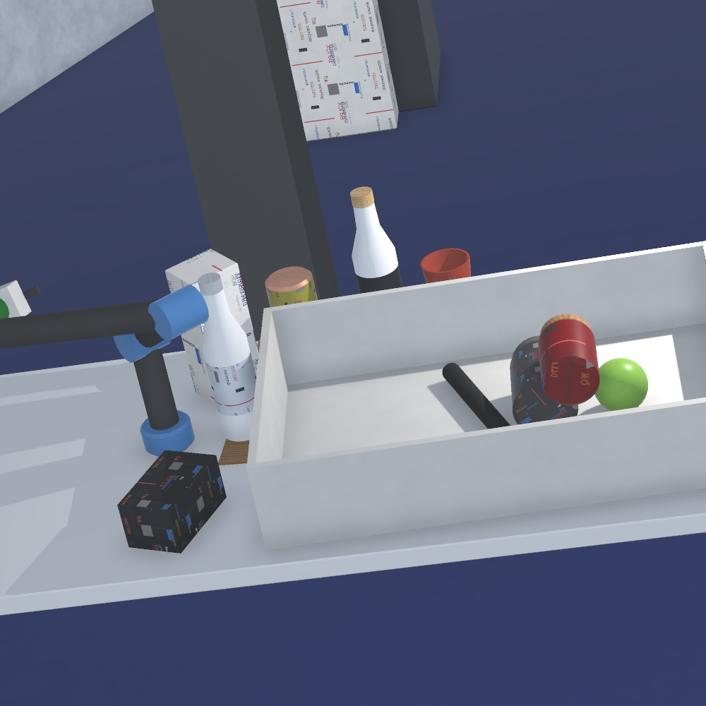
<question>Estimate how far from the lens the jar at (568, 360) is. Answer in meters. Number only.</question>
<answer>3.08</answer>
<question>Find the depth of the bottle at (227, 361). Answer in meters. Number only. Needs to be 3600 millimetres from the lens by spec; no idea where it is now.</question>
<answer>3.27</answer>
